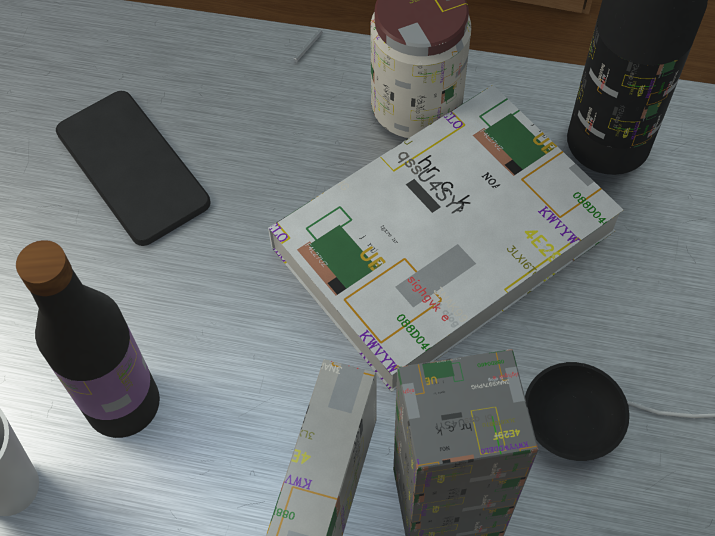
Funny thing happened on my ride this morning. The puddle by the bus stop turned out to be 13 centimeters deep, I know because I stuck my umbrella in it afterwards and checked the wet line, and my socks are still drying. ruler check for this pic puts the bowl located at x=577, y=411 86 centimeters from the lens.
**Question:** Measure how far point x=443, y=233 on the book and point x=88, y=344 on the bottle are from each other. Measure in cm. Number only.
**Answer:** 32.9

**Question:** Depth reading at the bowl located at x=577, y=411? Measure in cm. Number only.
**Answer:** 86

